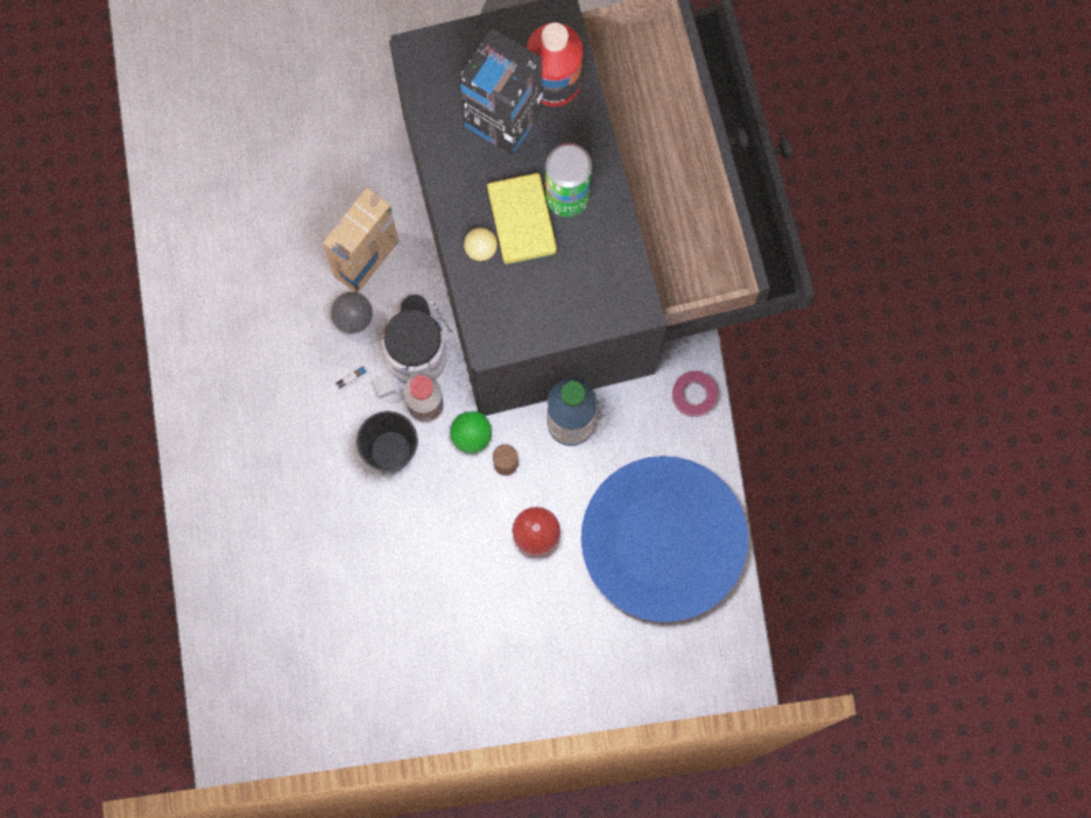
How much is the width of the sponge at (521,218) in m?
0.06 m
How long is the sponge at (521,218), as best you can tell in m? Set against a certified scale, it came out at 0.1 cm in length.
About 0.1 m, going by the photo. Is 0.1 cm a typo?
